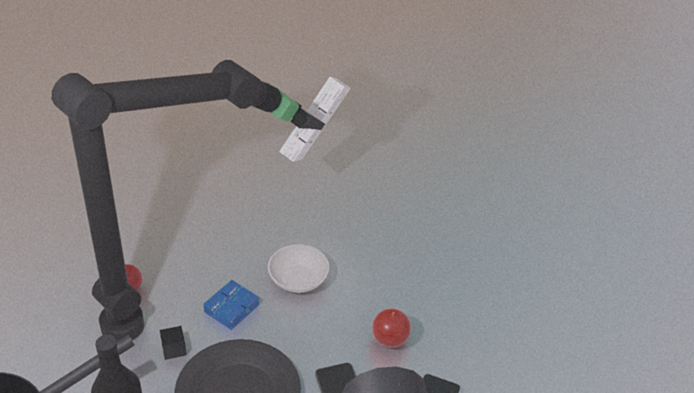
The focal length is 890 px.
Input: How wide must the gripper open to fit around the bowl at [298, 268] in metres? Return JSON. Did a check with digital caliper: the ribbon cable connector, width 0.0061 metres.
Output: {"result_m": 0.12}
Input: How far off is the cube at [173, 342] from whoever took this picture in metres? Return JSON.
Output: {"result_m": 1.64}
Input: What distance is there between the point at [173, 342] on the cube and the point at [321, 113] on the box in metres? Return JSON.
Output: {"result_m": 0.53}
